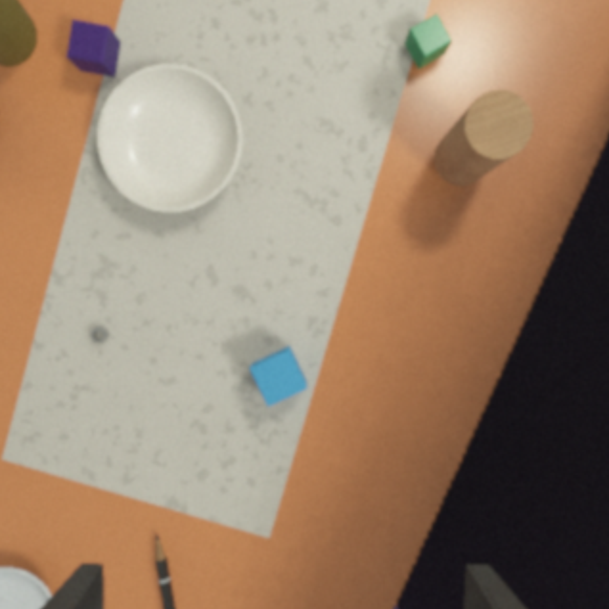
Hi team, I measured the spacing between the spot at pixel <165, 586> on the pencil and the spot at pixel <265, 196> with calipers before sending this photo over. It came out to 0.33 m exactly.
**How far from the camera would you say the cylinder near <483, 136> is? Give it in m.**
Approx. 0.343 m

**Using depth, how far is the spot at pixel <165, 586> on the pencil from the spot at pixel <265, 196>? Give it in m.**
0.33 m

